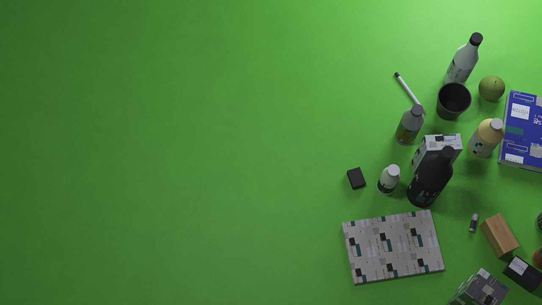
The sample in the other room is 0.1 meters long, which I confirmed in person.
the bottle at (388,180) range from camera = 1.88 meters
